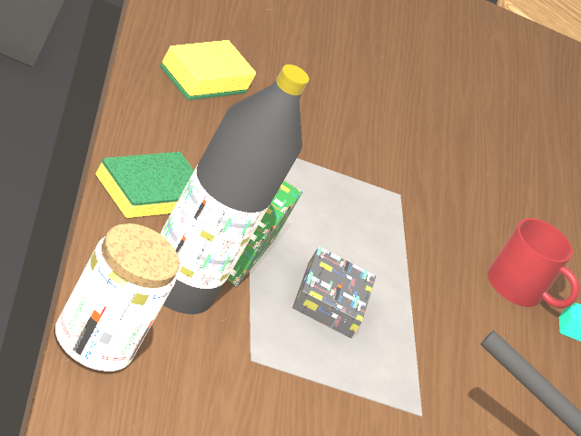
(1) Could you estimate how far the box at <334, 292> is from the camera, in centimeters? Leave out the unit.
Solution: 260
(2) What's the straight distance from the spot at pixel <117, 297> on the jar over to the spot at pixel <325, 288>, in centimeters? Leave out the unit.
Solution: 36
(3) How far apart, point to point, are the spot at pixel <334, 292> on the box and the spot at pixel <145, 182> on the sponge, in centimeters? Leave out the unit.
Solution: 25
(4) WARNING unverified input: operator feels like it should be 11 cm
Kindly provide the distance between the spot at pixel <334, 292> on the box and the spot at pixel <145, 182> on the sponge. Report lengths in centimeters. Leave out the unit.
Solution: 25
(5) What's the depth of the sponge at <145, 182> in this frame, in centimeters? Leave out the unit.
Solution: 261
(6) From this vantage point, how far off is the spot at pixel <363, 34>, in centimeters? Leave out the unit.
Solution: 312
